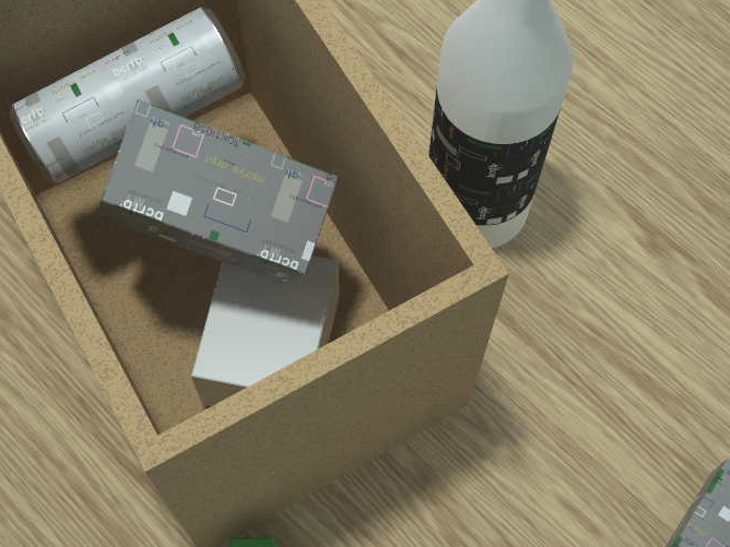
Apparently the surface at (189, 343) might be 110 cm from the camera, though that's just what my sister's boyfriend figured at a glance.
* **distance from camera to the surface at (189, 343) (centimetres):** 79.2
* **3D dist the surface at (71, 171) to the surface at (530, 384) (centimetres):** 33
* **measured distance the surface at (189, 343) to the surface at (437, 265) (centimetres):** 22.7
